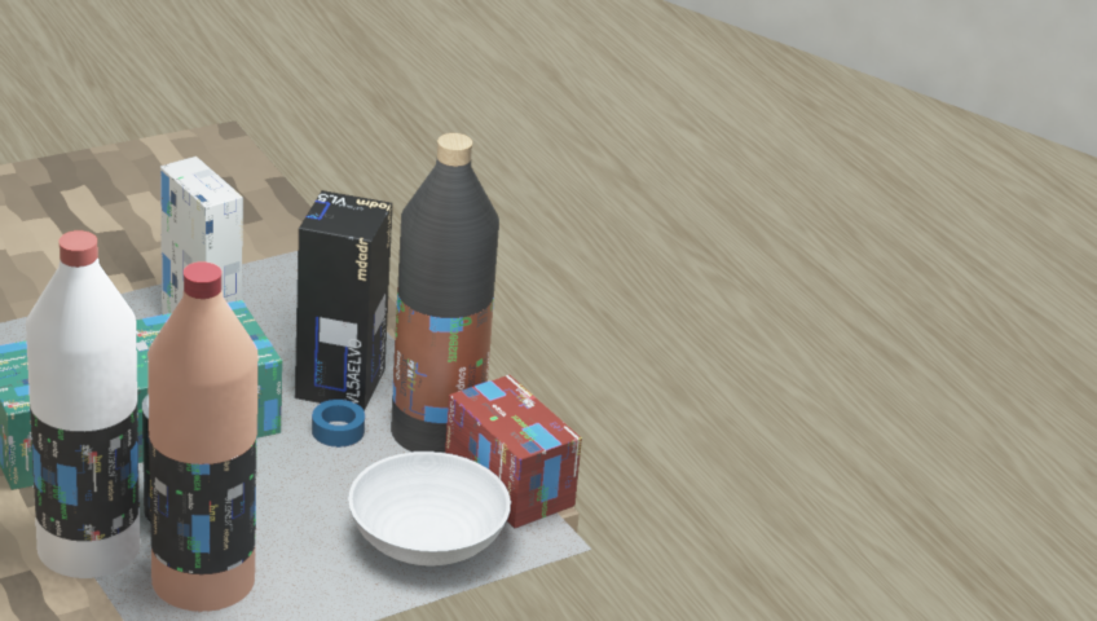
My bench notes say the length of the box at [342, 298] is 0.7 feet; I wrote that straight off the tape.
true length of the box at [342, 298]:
0.7 feet
